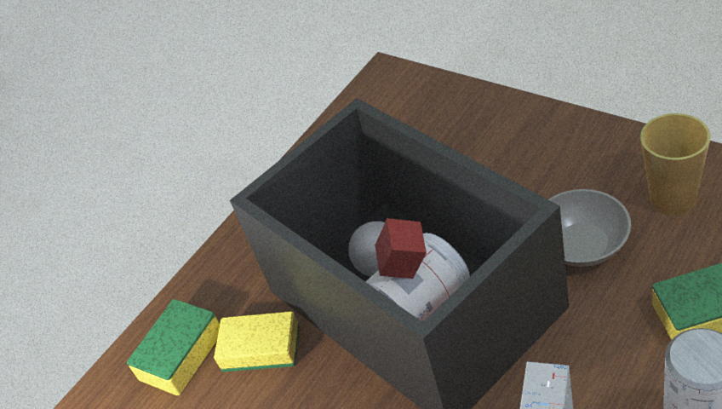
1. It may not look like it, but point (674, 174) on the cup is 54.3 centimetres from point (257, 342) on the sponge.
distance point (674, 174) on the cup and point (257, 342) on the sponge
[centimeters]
54.3 centimetres.
